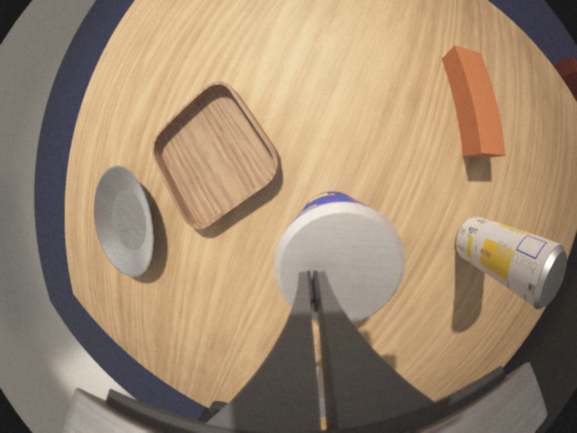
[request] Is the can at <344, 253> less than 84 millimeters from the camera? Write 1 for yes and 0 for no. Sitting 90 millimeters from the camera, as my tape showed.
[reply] 0
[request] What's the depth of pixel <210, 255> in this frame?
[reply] 241 millimeters
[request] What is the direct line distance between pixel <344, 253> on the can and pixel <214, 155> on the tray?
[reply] 186 millimeters
